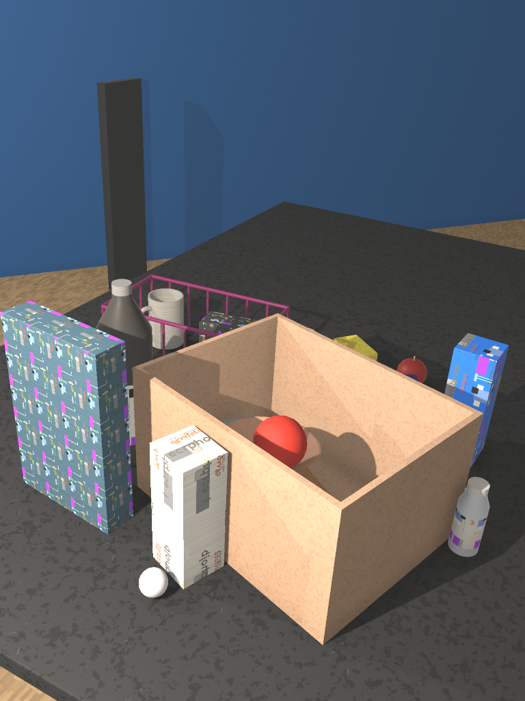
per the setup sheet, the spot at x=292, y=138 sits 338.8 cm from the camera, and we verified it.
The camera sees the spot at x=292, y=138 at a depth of 338.8 cm.
